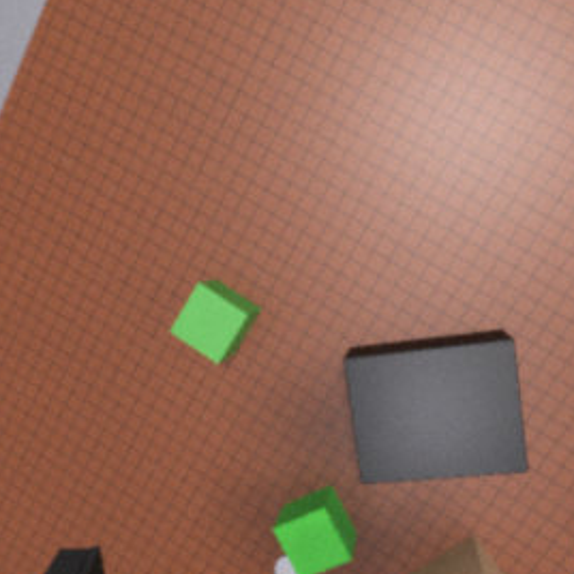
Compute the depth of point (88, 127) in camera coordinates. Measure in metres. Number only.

0.425

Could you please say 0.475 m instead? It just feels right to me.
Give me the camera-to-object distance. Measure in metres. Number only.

0.425

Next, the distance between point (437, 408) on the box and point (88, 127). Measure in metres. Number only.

0.301

